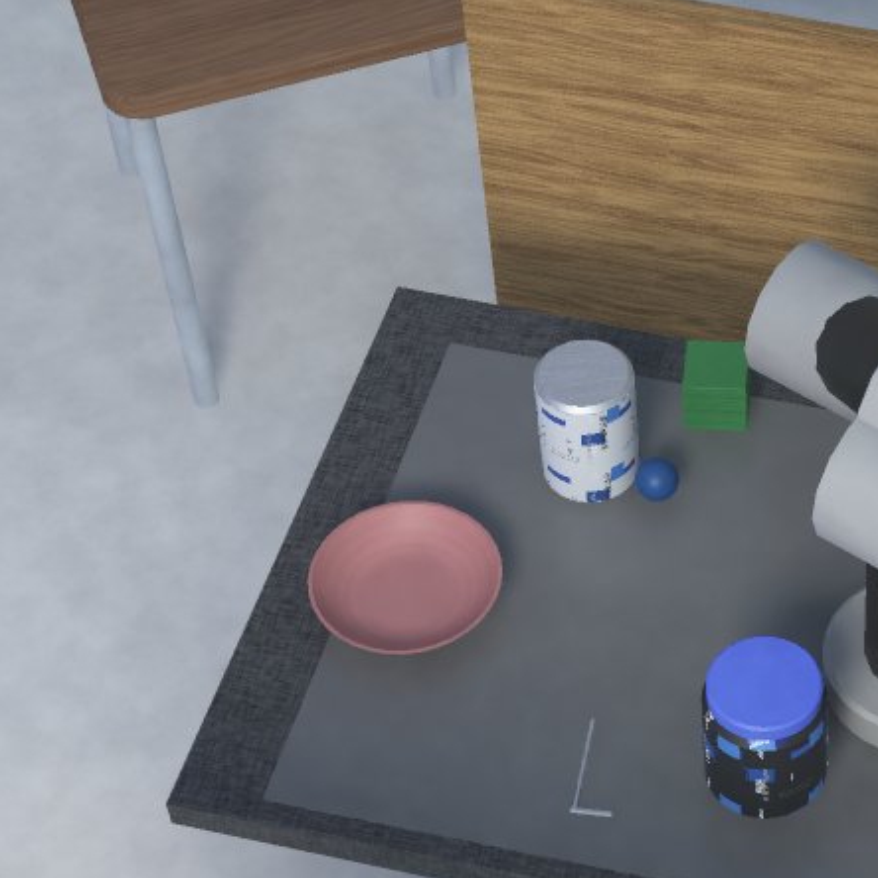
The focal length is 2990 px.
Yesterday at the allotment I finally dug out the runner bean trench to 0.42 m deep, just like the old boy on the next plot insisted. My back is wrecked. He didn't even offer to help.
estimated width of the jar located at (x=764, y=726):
0.08 m
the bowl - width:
0.14 m
